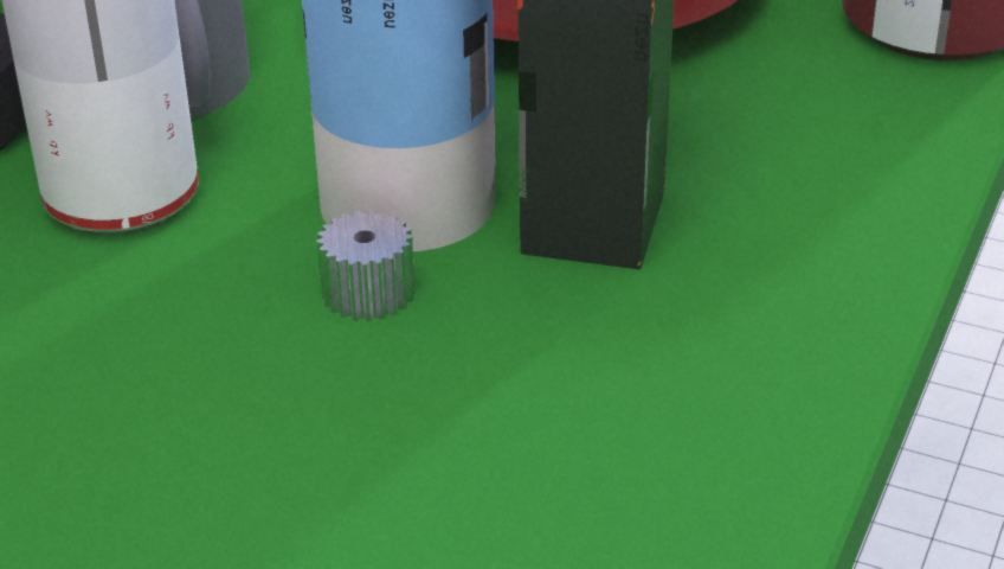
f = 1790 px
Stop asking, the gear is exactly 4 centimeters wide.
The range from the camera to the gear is 76 centimeters.
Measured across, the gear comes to 4 centimeters.
